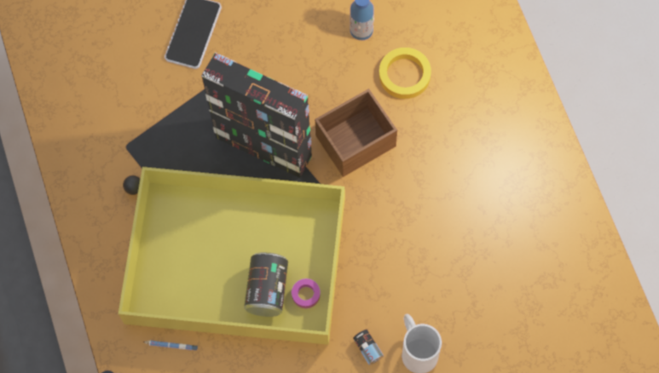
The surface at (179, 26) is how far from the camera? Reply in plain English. That's 2.99 meters.
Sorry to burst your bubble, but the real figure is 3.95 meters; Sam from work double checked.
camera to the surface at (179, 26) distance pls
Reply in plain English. The depth is 3.95 meters.
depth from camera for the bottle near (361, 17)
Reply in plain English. 3.82 meters.
